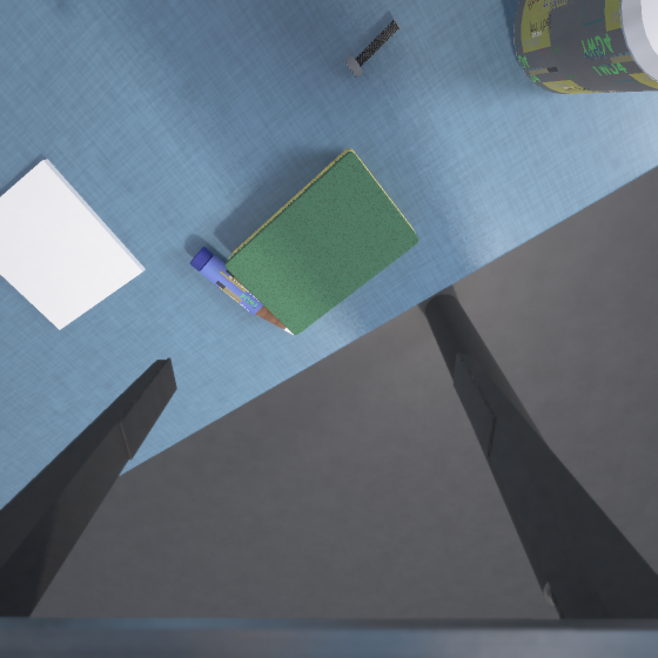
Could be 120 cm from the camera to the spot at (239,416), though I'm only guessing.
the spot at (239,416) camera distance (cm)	125.1
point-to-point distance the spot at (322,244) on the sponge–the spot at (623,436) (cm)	138.8
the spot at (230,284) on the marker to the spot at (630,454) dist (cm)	147.8
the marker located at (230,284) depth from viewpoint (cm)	29.9
